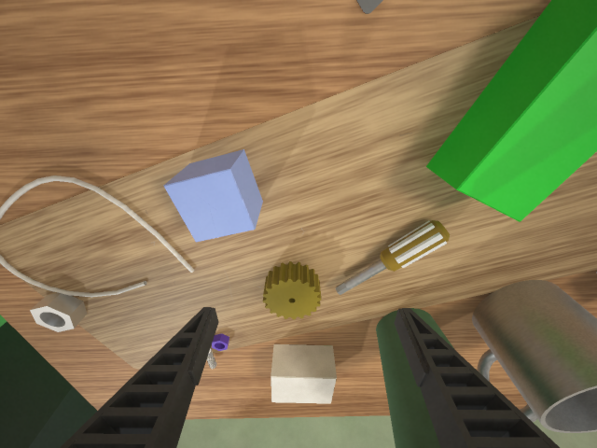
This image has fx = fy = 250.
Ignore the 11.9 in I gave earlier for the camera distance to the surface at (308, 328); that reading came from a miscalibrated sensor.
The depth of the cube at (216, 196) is 5.4 in.
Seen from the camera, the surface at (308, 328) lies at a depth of 10.1 in.
